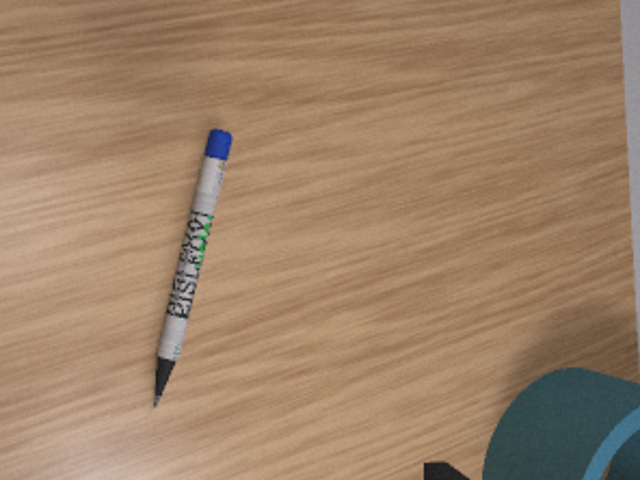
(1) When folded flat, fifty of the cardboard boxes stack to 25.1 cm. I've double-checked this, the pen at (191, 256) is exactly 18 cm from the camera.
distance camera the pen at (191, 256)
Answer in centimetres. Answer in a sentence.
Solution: The answer is 18 cm.
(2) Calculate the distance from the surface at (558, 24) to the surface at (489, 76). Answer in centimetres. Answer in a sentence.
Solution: It comes to 3.4 cm.
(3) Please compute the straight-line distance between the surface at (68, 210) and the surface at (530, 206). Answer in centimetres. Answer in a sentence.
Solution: It comes to 16.3 cm.
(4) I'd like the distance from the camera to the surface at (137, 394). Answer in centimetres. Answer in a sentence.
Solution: It's 18.1 cm away.
